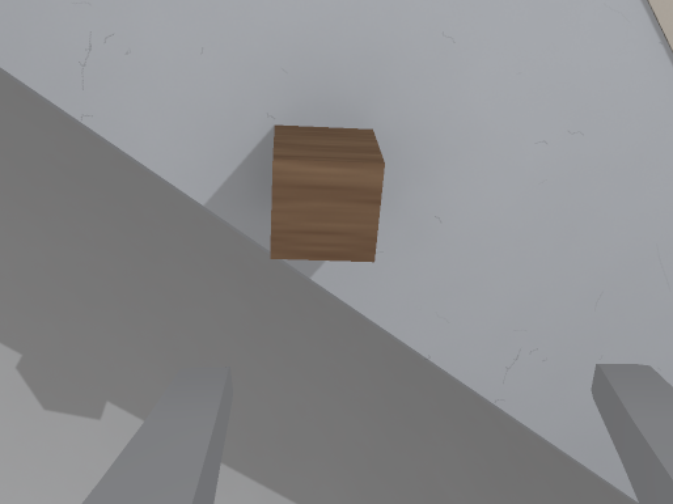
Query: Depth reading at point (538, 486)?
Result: ~74.4 cm
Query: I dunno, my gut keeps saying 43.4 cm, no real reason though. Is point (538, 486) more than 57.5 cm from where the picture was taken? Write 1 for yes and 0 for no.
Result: 1
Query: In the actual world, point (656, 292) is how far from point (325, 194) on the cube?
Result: ~13.8 cm
